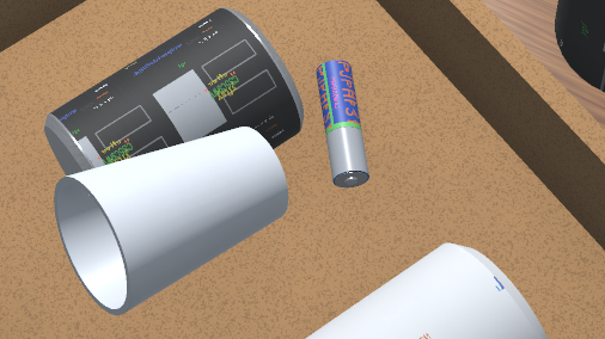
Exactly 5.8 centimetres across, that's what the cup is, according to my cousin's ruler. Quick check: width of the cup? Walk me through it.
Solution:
Actual span ≈ 5.8 cm (your figure)
So the width is 5.8 cm.
